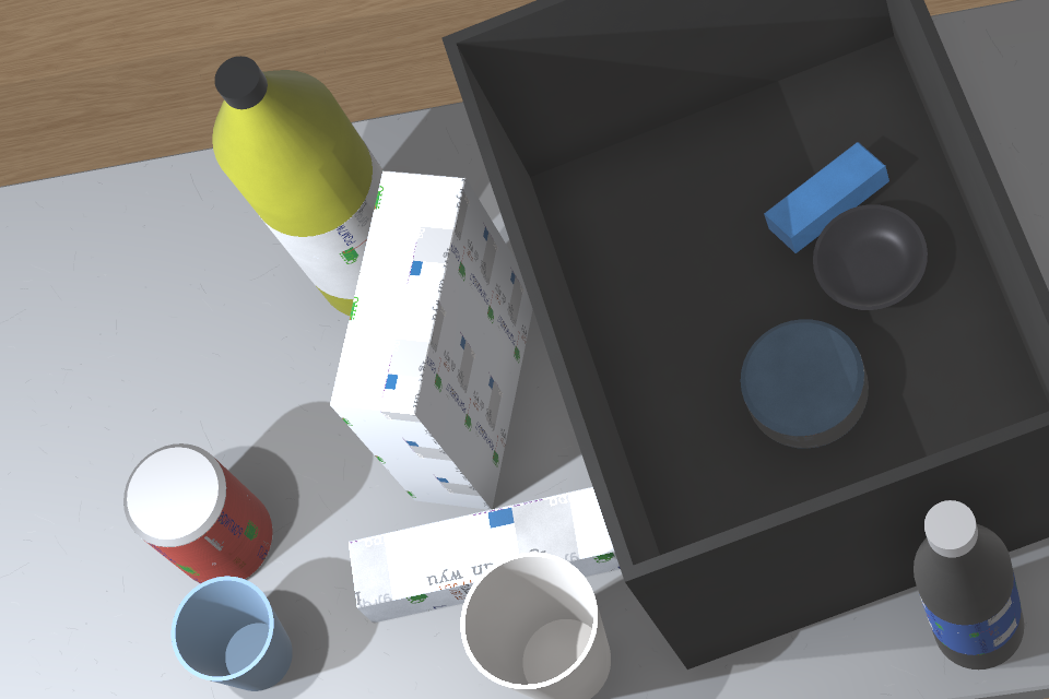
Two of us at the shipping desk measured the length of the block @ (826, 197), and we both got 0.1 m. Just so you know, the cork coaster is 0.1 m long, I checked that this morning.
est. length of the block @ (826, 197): 0.1 m
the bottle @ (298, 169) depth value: 1.9 m
